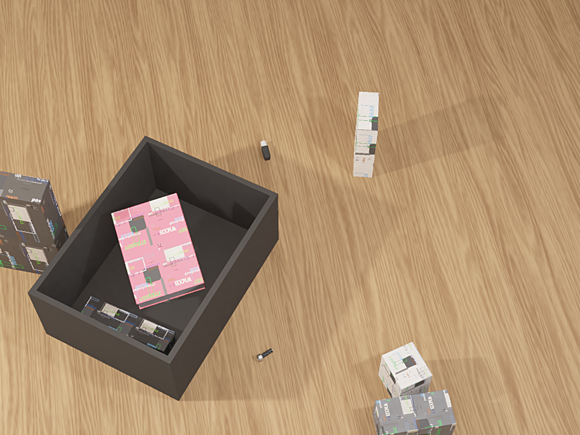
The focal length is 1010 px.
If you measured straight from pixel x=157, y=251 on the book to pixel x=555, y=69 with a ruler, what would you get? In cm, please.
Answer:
105
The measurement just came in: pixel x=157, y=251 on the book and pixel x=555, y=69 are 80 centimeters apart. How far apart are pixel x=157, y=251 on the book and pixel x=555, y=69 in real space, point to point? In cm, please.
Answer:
80
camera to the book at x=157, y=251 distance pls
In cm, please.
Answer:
145
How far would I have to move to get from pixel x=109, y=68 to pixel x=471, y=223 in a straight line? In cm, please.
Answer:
69
